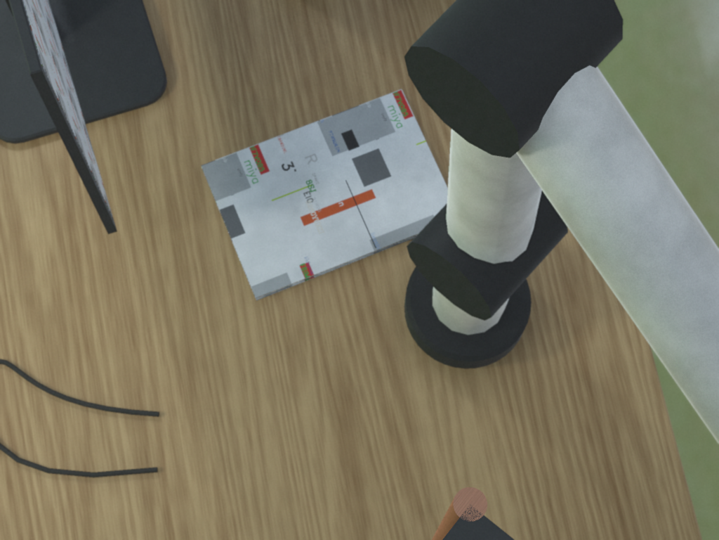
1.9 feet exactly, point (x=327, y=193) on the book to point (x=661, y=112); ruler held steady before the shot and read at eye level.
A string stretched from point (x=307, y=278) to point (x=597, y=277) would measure 0.8 feet.
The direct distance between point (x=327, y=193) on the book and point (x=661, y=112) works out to 1.9 feet.
